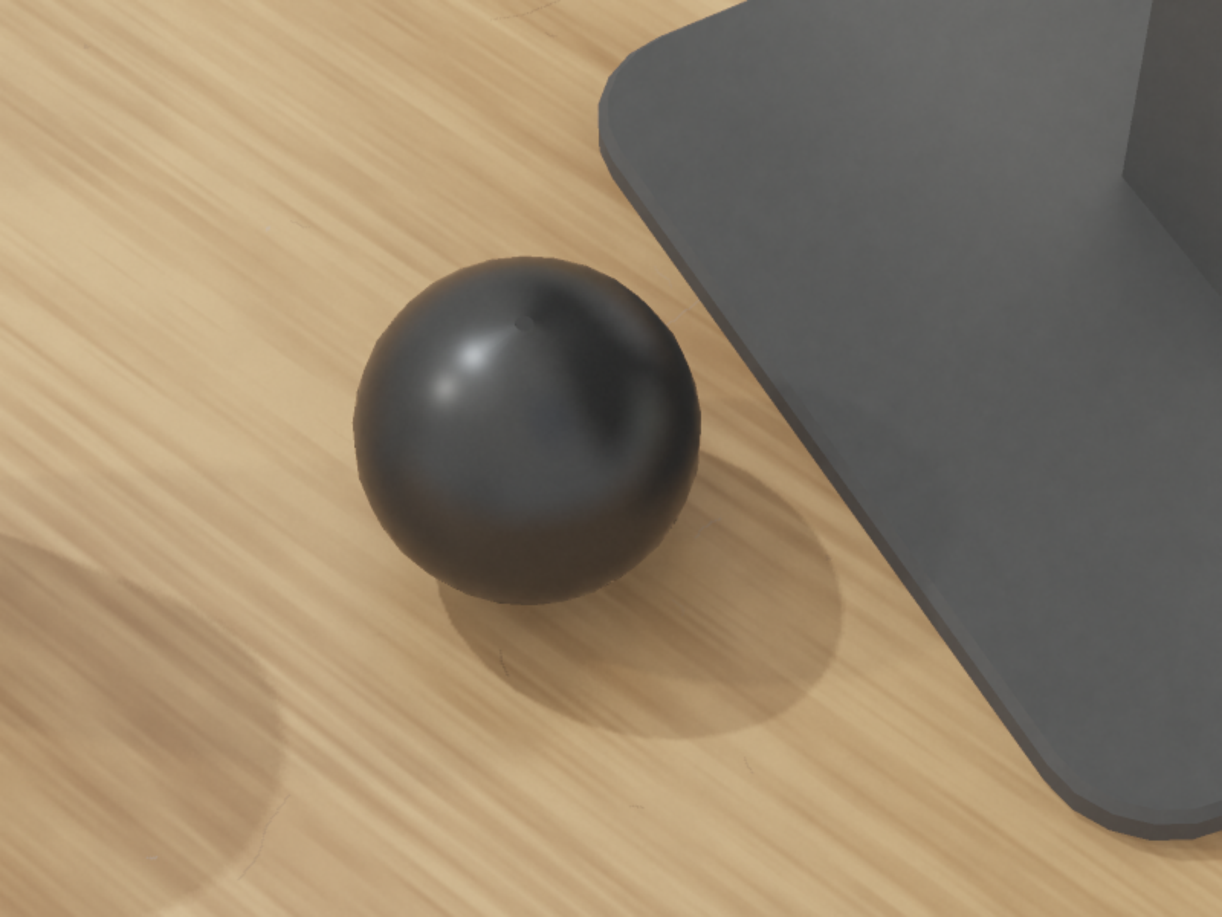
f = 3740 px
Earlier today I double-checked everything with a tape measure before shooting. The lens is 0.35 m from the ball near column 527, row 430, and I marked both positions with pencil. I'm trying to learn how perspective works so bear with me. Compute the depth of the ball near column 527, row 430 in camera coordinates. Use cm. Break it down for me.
Distance ≈ 35.0 cm (your figure)
No estimate is needed, so the answer is 35.0 cm.
